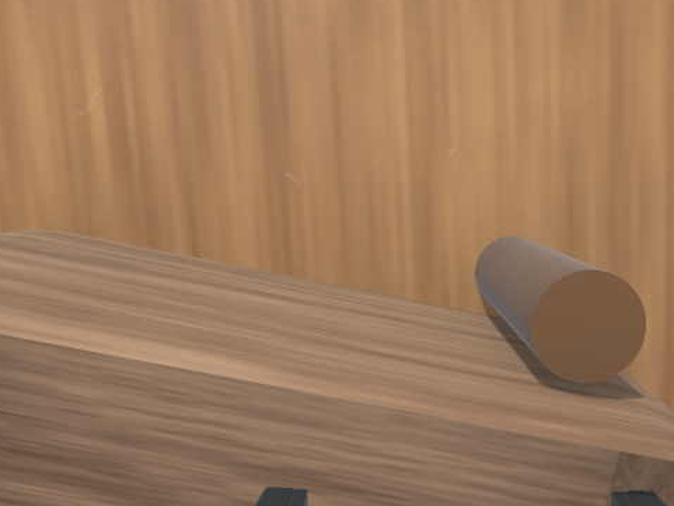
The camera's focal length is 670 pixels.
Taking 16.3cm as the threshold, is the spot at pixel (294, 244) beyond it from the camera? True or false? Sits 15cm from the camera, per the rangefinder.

false

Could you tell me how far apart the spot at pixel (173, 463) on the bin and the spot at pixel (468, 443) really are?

around 6.7cm

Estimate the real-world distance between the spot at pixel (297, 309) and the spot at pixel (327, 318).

around 0.6cm

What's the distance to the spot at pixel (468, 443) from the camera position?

around 15cm

